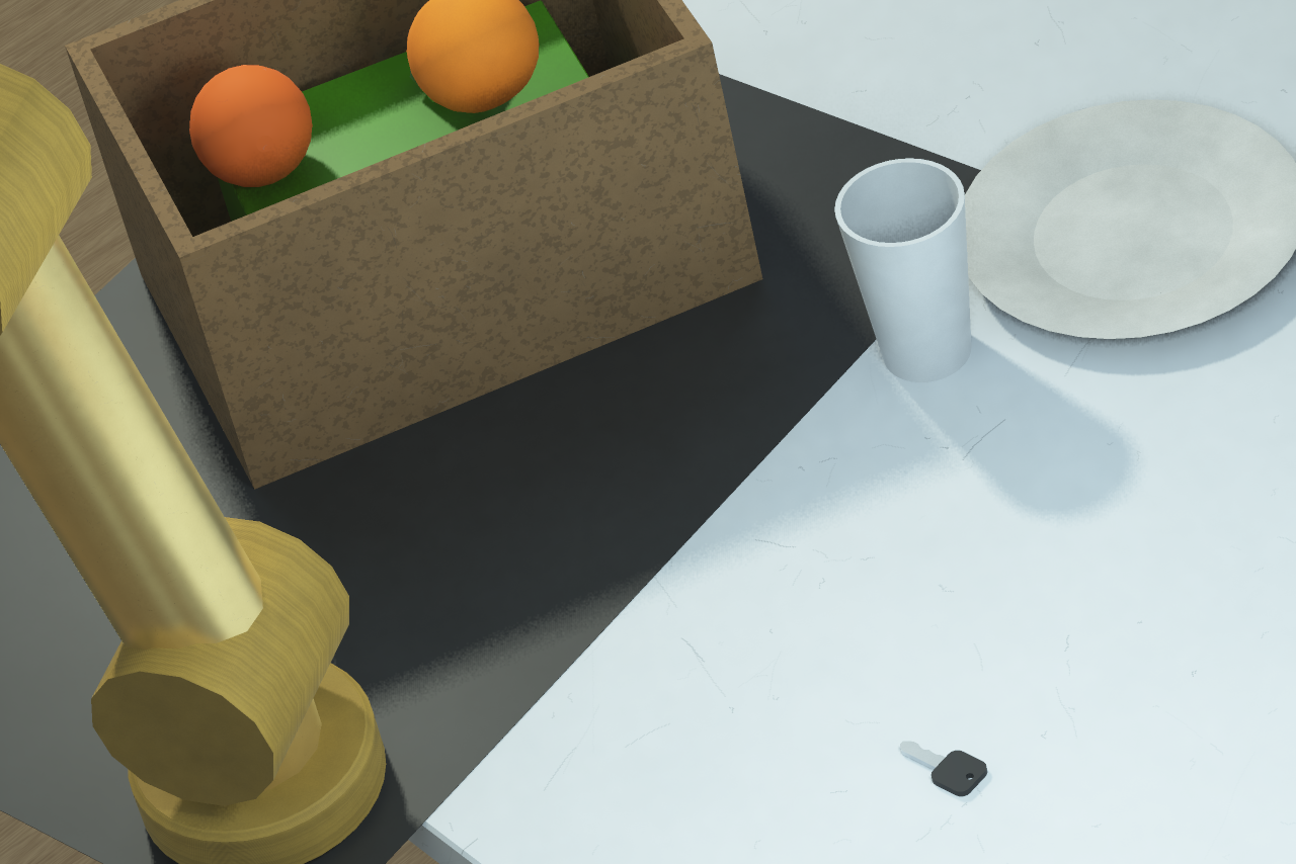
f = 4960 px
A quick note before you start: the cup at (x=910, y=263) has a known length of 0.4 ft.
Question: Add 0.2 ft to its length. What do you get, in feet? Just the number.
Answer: 0.6

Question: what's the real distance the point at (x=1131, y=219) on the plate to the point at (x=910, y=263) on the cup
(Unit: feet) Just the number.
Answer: 0.6

